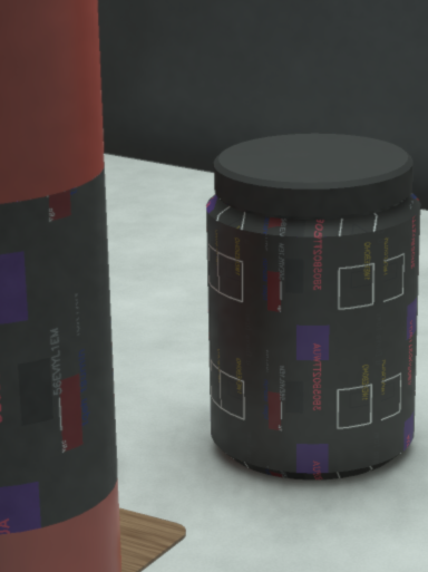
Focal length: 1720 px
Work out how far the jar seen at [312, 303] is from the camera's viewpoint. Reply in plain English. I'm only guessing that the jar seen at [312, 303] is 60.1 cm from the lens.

The camera is separated from the jar seen at [312, 303] by 67.4 cm.

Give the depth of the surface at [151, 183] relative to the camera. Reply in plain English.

Along the camera's viewing axis, the surface at [151, 183] is 113.4 cm out.

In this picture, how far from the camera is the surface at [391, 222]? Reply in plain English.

The distance between the lens and the surface at [391, 222] is 67.7 cm.

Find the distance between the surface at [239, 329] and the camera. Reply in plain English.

The camera sees the surface at [239, 329] at a depth of 69.2 cm.

